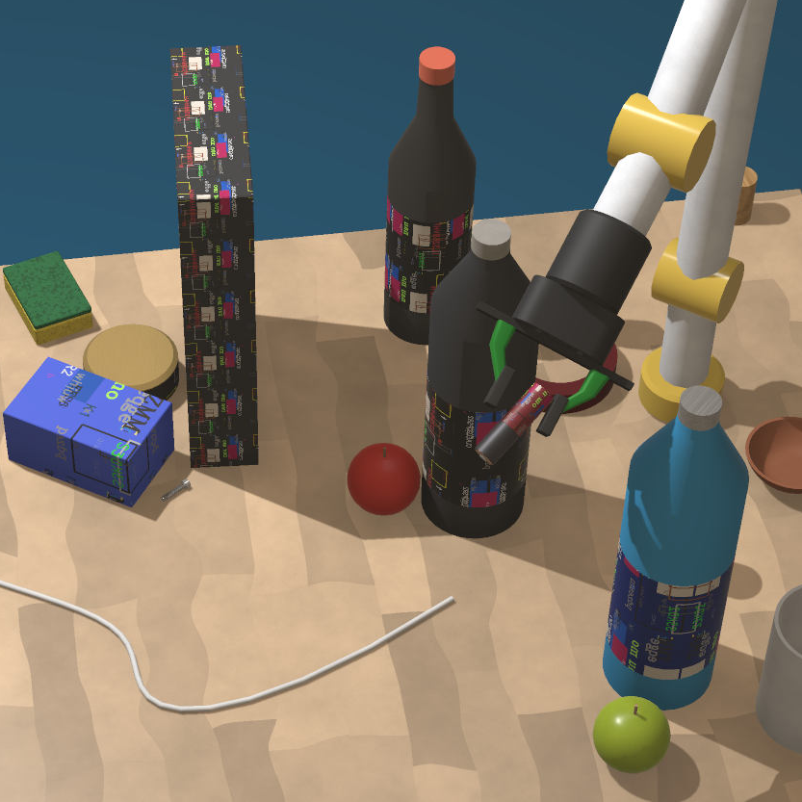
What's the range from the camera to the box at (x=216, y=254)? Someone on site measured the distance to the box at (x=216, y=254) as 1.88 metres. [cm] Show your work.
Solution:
Depth = 188.0 cm, as given
No estimate is needed, so the answer is 188.0 cm.
